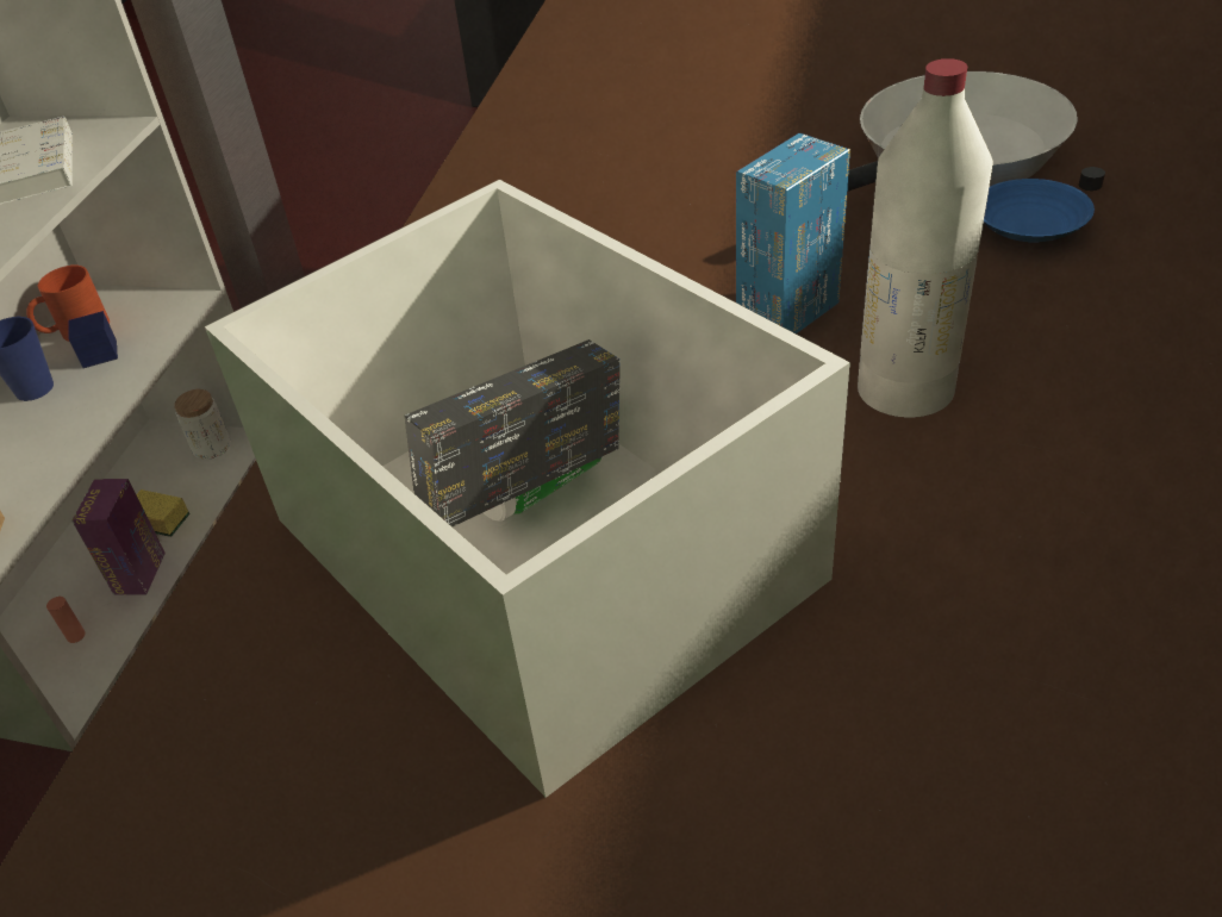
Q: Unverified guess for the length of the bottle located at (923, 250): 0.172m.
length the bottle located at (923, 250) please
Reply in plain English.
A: It comes to about 0.314m.
